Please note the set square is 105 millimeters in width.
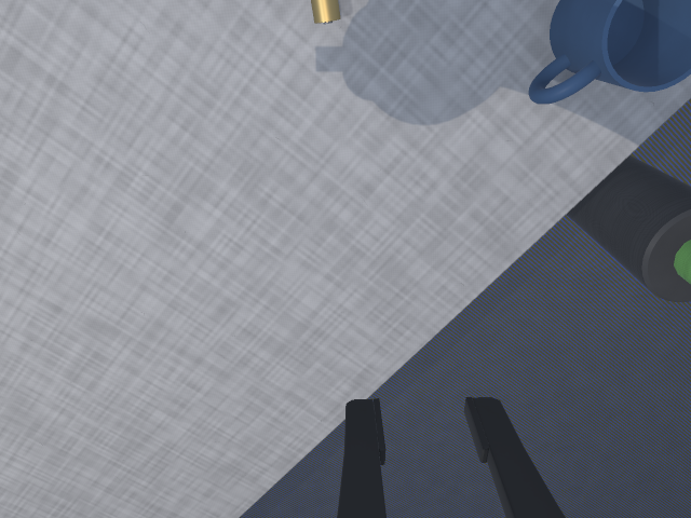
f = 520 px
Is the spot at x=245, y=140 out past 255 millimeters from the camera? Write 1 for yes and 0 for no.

1

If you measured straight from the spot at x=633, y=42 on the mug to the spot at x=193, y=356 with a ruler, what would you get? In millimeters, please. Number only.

441

